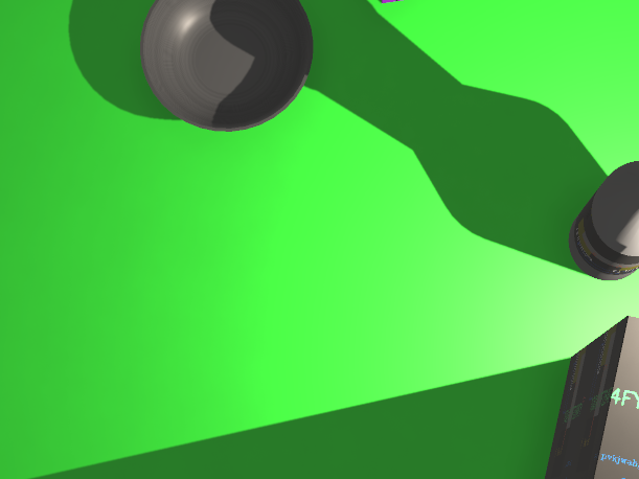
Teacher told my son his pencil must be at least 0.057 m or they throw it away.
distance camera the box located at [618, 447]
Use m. 1.3 m
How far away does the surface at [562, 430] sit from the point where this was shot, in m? 1.6 m
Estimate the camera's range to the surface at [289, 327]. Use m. 1.6 m
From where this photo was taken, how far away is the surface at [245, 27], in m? 1.7 m
